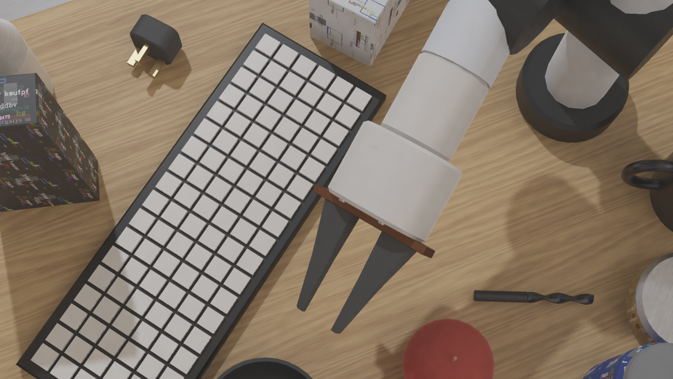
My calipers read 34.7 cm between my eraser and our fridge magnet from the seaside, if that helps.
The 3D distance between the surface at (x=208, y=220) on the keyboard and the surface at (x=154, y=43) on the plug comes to 16.1 cm.
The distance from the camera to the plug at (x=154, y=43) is 82.1 cm.
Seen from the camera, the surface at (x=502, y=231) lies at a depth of 81.6 cm.
